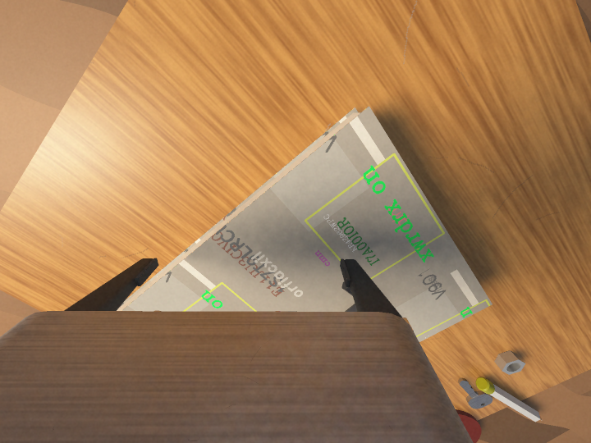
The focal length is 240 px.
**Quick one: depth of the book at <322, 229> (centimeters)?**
12.3 cm

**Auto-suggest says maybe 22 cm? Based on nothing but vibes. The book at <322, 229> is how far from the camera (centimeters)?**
12.3 cm

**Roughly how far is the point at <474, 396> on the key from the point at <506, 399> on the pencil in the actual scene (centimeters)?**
2.3 cm

